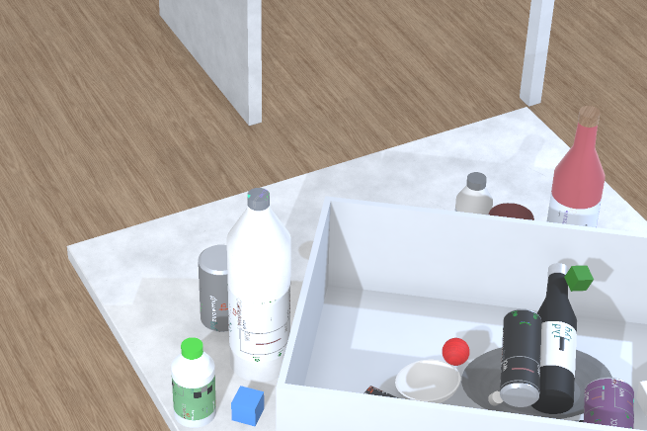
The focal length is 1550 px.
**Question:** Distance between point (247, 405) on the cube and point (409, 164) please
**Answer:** 0.65 m

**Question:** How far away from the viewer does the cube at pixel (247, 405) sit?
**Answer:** 2.15 m

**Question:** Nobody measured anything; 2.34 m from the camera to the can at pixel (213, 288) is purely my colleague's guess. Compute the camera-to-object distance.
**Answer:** 2.25 m

